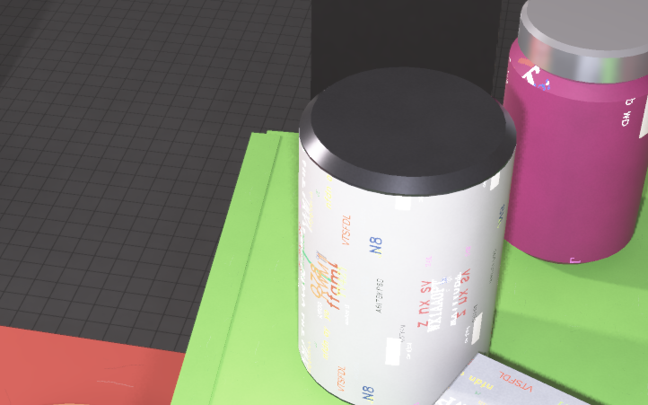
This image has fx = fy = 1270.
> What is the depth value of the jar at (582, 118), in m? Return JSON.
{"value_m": 0.492}
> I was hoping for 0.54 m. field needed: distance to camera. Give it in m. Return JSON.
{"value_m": 0.492}
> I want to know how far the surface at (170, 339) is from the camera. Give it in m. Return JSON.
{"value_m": 2.097}
